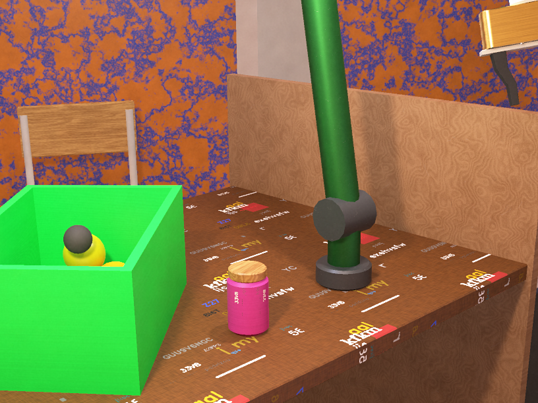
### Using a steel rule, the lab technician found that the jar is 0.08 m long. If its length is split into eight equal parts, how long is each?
0.01 m

